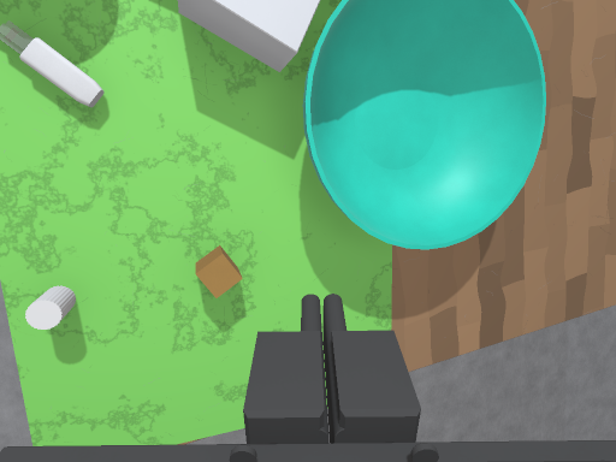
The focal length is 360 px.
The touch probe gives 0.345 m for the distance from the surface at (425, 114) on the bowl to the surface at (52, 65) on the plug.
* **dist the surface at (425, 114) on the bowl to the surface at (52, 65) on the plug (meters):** 0.345
